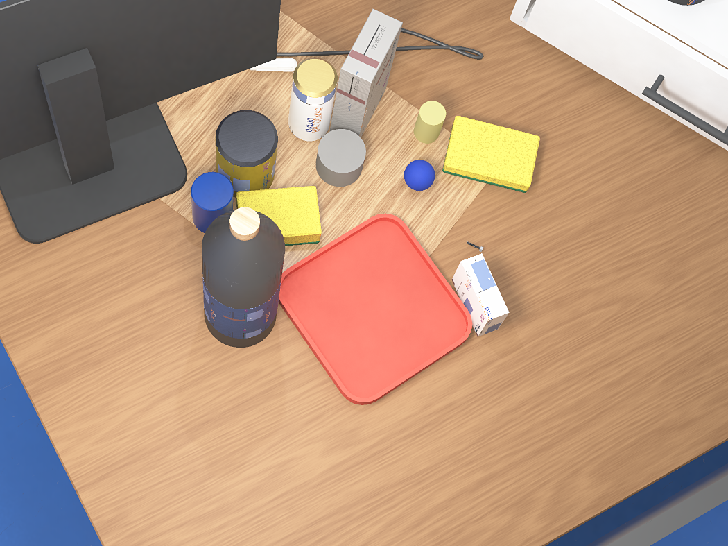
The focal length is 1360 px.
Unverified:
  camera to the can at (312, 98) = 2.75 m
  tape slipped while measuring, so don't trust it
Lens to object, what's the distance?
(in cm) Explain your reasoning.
True span ≈ 5.1 cm
Edges: (291, 96), (332, 102)
Apparent span = √((332 - 291)² + (102 - 96)²) = 41 px
Distance from the camera = focal length · true span / apparent span = 1360 · 5.1 / 41 = 169.2 cm
